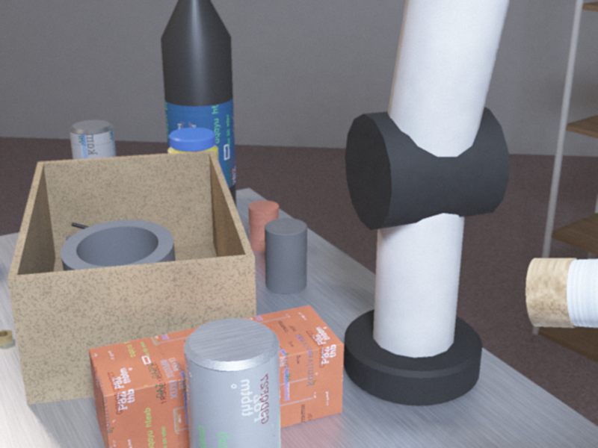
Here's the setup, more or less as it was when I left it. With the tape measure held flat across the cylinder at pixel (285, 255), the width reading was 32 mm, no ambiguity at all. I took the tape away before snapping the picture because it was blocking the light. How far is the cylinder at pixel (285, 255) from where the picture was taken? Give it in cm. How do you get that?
Real size ≈ 3.2 cm (as stated)
Endpoints: (265, 256), (306, 256)
Apparent size = 306 - 265 = 41 px
Focal length ≈ 810 px
Depth = focal length · real size / apparent size = 810 · 3.2 / 41 = 63.2 cm
